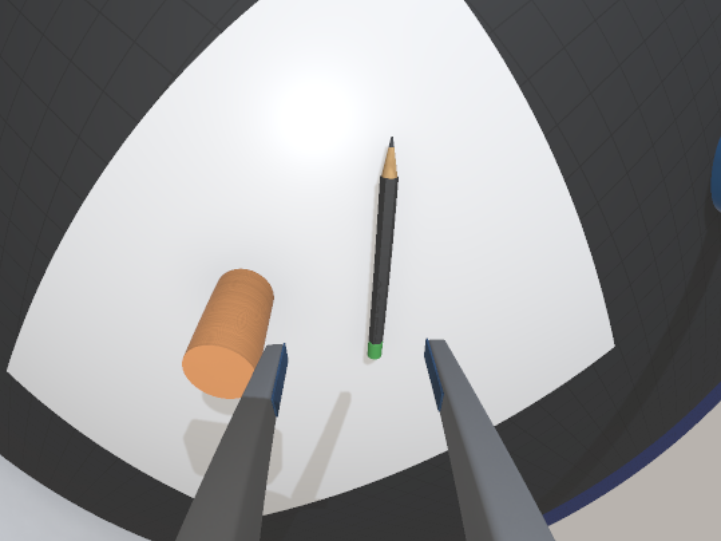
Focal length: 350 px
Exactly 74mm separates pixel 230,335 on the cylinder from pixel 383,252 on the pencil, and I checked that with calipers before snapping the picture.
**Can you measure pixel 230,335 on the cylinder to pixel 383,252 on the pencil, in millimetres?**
I'll go with the given 74mm.

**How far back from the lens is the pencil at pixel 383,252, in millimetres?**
The depth is 156mm.

